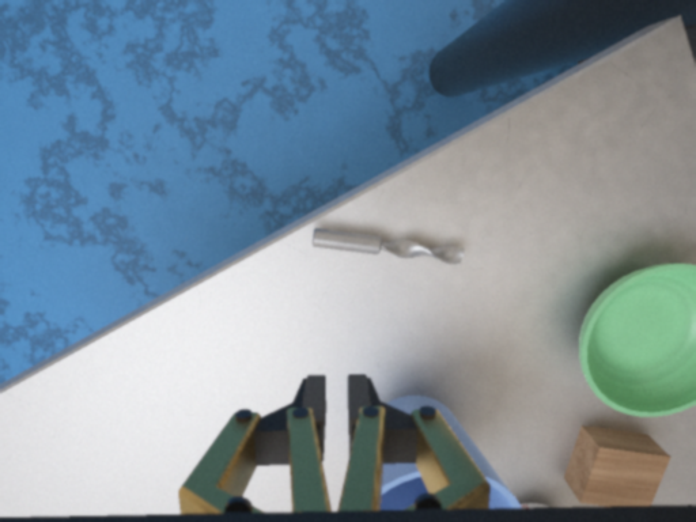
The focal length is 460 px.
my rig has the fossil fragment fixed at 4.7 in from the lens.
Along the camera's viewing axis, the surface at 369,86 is 34.6 in out.
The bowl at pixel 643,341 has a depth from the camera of 11 in.
